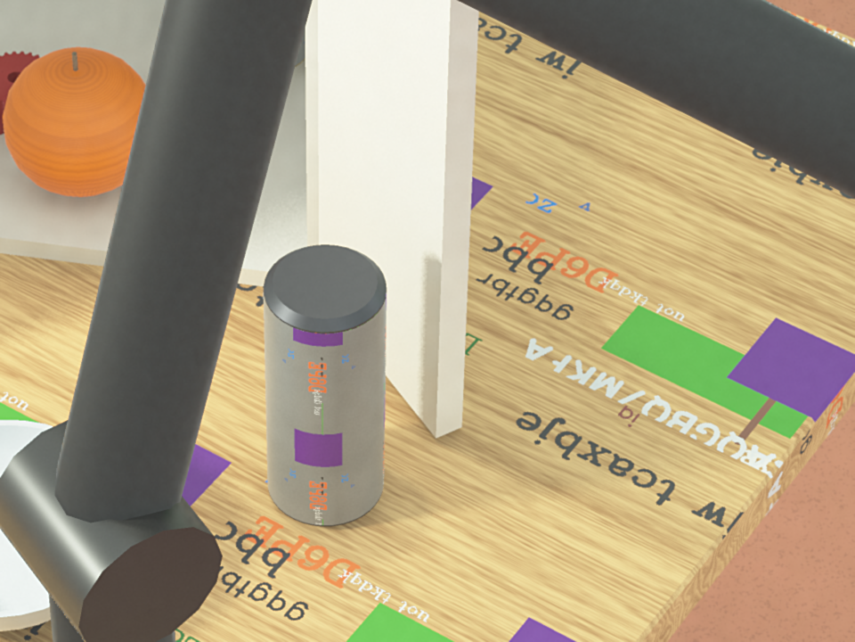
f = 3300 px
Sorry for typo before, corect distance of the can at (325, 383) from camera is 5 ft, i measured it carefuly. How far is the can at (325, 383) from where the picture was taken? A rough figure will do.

Depth: 5 ft.

